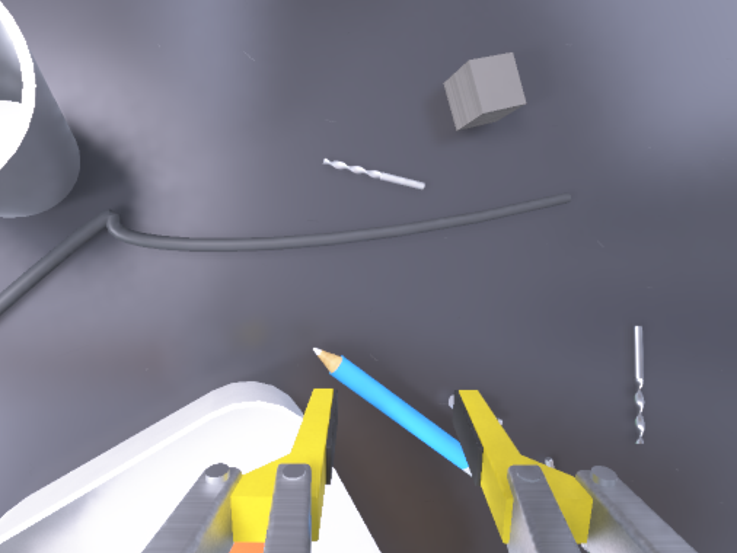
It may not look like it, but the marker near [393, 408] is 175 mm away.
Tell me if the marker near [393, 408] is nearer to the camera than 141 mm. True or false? false
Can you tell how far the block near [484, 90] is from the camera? Depth: 175 mm.
